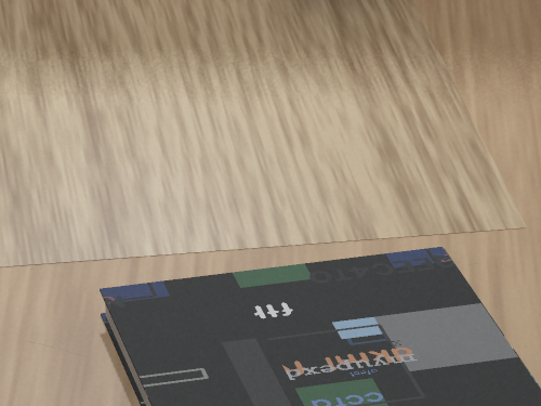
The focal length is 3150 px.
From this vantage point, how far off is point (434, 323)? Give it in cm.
approx. 116.4 centimeters
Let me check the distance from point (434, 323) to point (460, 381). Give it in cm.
approx. 4.7 centimeters
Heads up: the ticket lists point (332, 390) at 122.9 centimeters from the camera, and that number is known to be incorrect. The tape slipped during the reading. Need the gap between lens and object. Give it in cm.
approx. 111.8 centimeters
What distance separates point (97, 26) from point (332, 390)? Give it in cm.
approx. 39.3 centimeters
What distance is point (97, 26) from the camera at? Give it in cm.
approx. 146.7 centimeters
